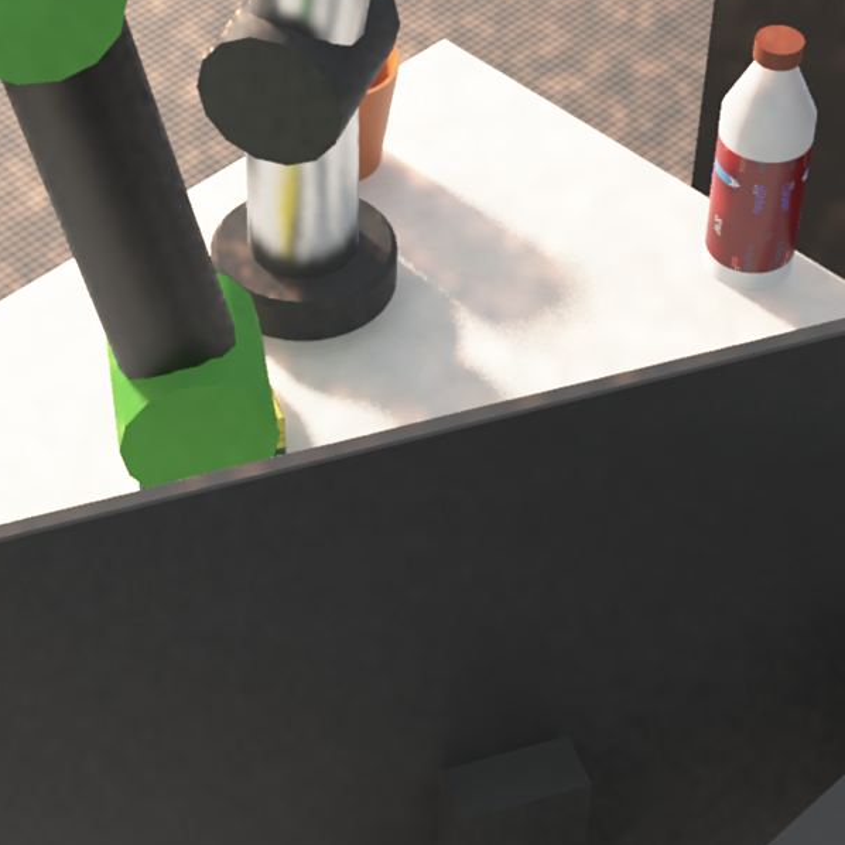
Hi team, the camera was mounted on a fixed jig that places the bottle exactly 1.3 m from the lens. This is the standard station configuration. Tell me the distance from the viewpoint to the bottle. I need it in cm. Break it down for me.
Depth ≈ 130.0 cm (from the question)
There's nothing to calculate: the depth is 130.0 cm.
